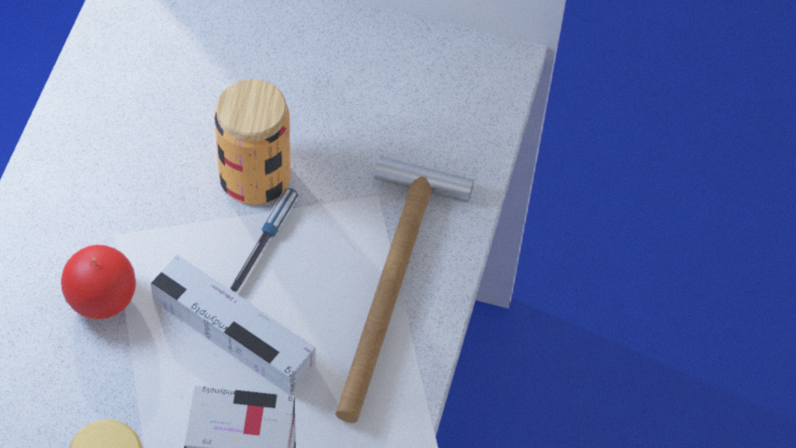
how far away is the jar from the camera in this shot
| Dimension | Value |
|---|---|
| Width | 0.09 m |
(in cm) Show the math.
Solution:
Physical size ~ 9.0 cm (as stated)
Edges: (216, 143), (289, 139)
Apparent size = sqrt((289 - 216)**2 + (143 - 139)**2) = 73 px
Focal length ~ 1820 px
Depth = focal length * physical size / apparent size = 1820 * 9.0 / 73 = 224.4 cm
